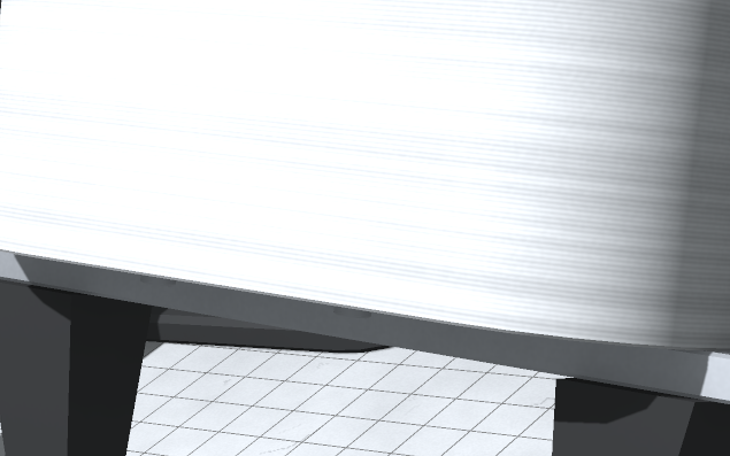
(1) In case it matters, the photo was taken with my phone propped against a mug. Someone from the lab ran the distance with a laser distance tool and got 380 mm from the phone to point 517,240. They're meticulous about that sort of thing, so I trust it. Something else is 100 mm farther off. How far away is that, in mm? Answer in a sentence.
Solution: That comes to 480 mm.
